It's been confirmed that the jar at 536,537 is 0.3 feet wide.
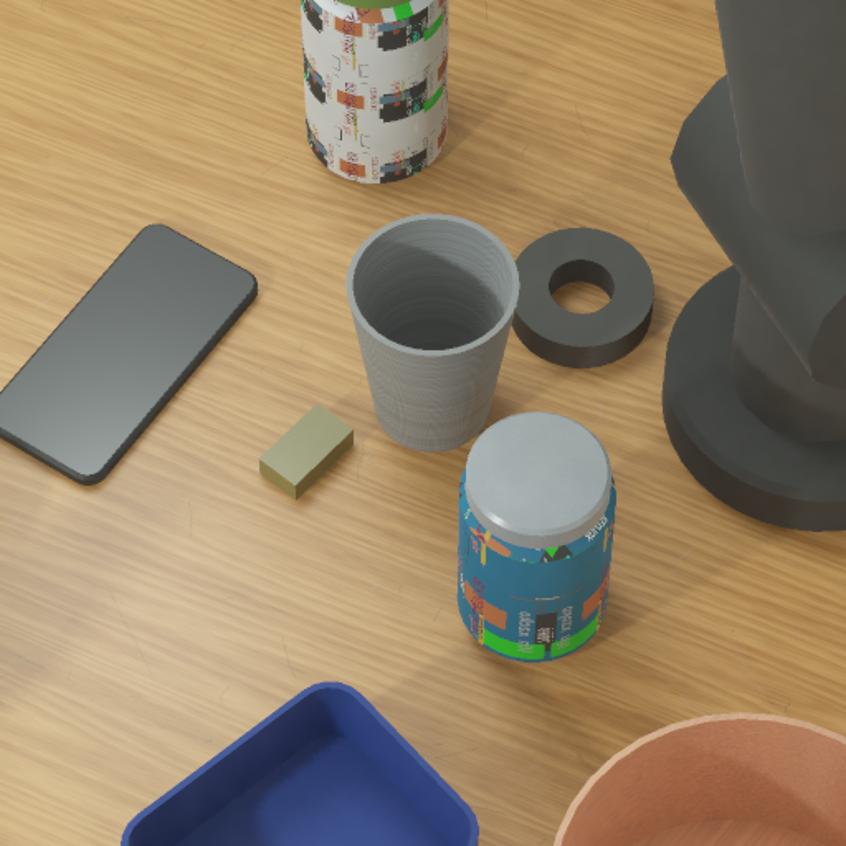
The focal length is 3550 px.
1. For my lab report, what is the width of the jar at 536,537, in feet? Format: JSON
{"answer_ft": 0.3}
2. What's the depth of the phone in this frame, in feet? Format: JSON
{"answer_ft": 7.6}
